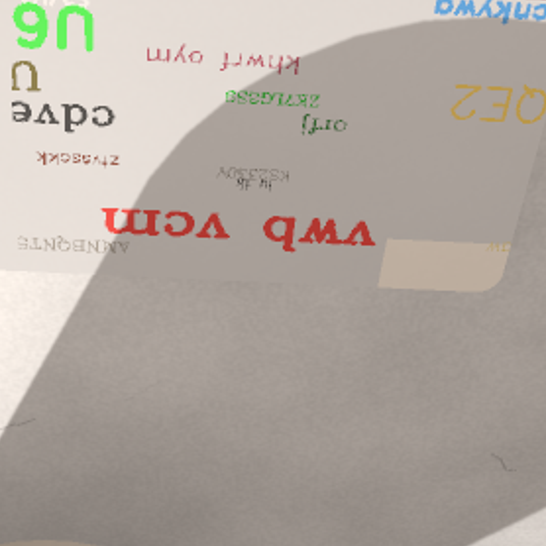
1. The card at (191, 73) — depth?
4.7 inches
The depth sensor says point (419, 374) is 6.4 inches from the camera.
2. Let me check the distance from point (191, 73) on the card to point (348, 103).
0.8 inches
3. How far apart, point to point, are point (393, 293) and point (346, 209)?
0.7 inches
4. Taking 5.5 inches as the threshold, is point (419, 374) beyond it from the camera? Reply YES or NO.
YES
